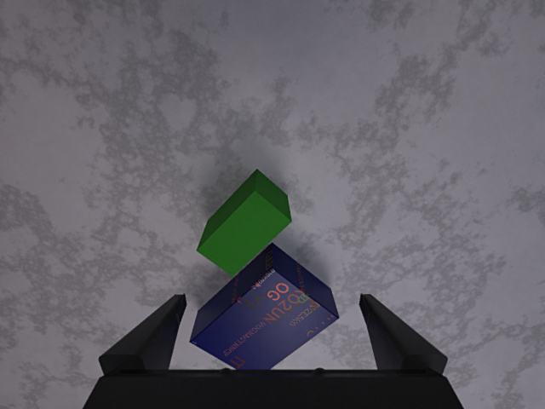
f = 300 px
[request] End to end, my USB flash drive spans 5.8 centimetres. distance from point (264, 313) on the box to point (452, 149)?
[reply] 17.8 centimetres
